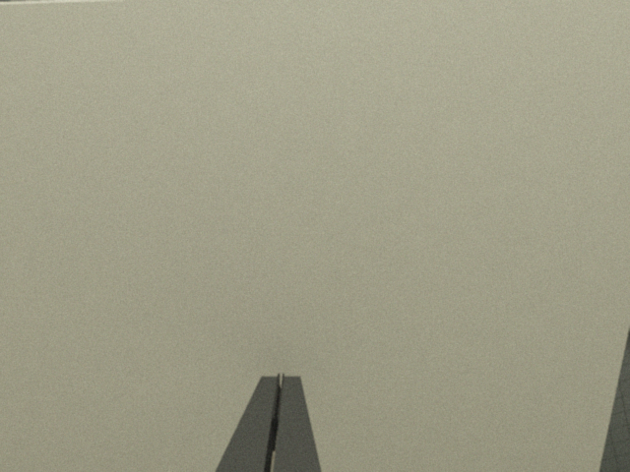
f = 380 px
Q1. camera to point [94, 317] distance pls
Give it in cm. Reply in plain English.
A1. About 13 centimeters.

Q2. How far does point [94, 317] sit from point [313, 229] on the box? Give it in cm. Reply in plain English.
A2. Around 8 centimeters, point to point.

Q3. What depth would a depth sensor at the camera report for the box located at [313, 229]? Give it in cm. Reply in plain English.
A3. That's 12 centimeters.

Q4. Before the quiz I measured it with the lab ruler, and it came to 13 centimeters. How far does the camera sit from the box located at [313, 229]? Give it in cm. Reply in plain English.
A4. The answer is 13 centimeters.

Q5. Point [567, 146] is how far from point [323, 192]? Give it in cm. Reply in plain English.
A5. Straight line: 8 centimeters.

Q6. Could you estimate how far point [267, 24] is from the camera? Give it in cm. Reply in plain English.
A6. It's 11 centimeters away.

